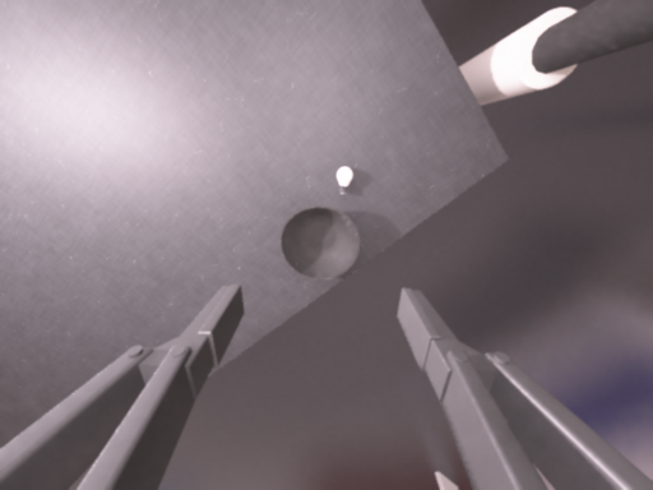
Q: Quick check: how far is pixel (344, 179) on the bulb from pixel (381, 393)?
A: 183.2 cm
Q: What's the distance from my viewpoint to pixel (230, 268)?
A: 49.7 cm
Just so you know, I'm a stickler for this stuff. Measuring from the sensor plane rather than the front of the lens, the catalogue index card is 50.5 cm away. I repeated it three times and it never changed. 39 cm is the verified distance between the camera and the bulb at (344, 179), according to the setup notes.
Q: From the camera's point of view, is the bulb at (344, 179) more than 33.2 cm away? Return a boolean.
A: true
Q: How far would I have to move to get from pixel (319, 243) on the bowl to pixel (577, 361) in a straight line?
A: 211.2 cm
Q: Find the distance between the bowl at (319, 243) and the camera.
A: 45.9 cm
